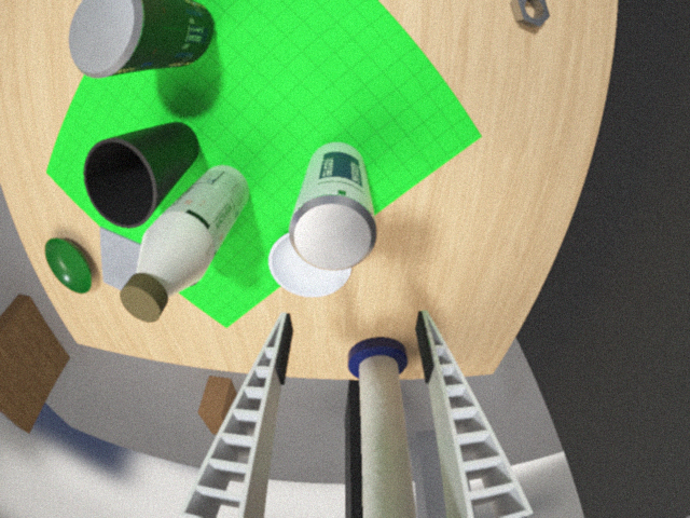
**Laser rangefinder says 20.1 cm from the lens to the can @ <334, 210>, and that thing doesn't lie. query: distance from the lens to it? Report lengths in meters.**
0.201 meters.

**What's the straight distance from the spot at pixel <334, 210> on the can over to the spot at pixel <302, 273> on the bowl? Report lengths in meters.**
0.23 meters.

